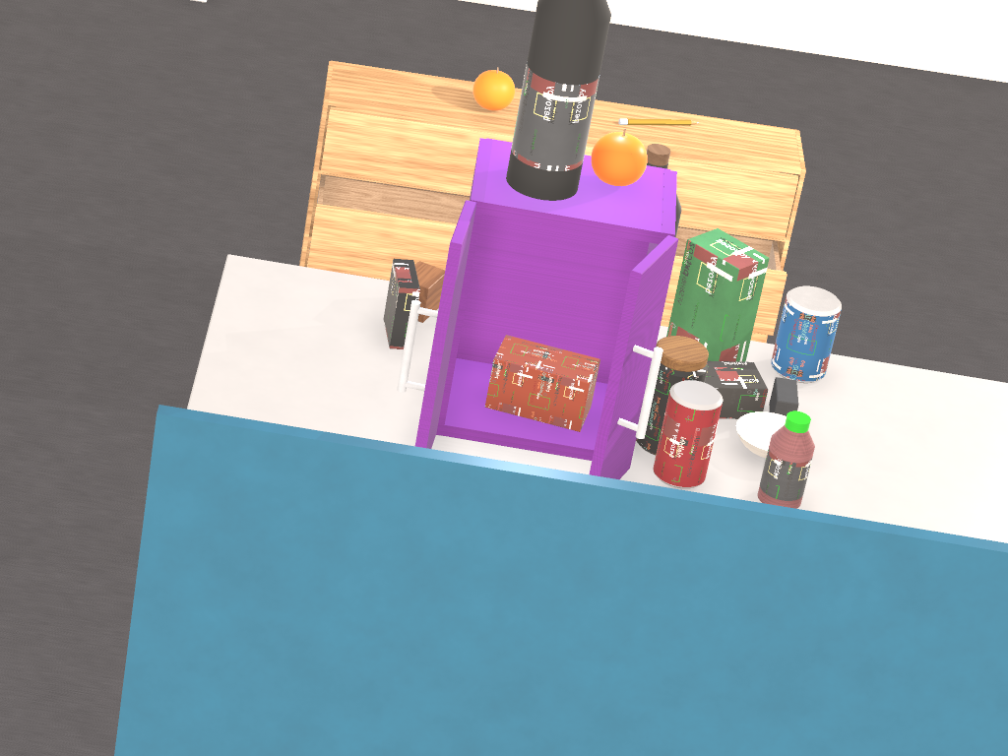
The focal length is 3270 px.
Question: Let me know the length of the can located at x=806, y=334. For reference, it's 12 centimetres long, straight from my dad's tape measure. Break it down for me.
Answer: Physical size = 12.0 cm (as stated)
There's nothing to calculate: the length is 12.0 cm.
